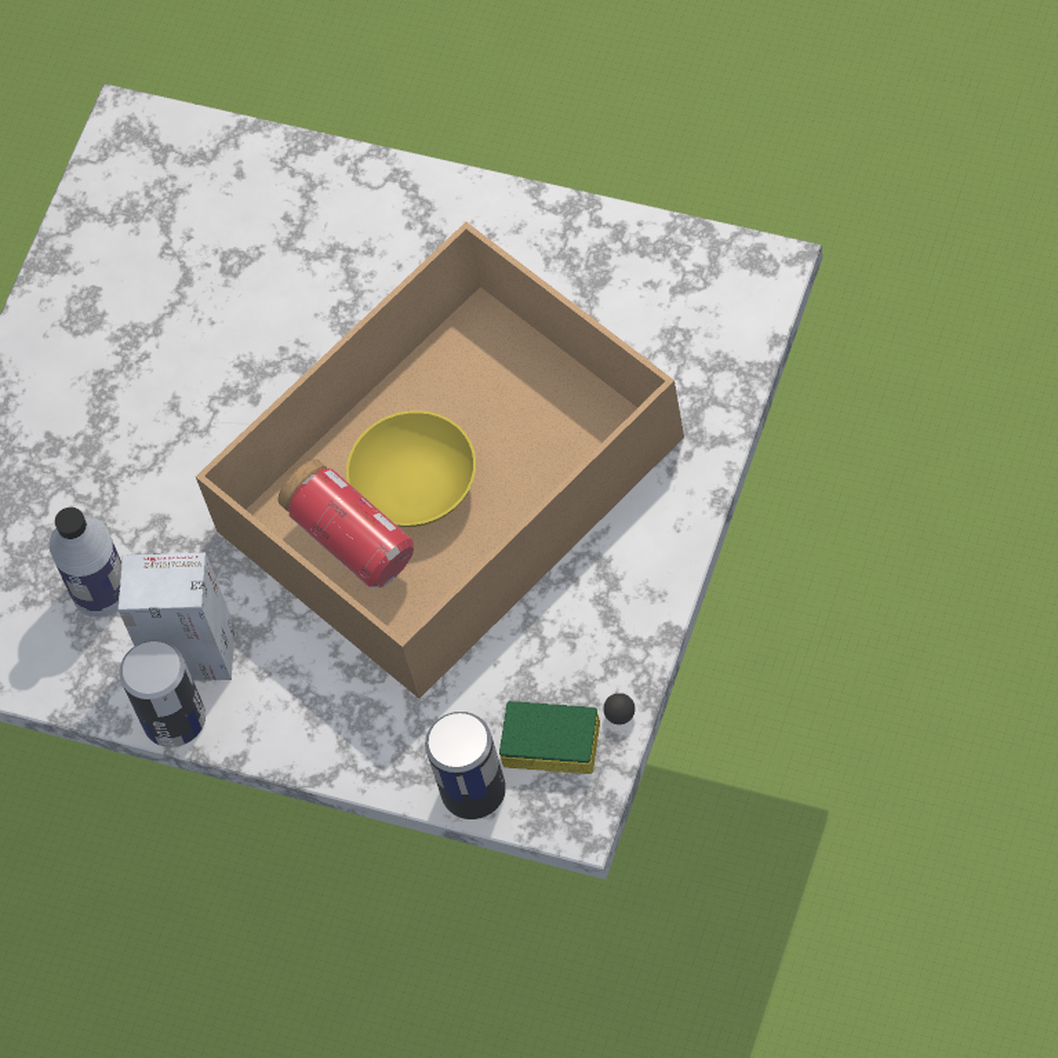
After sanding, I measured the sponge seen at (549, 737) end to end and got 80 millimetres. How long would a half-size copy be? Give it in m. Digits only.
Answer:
0.04
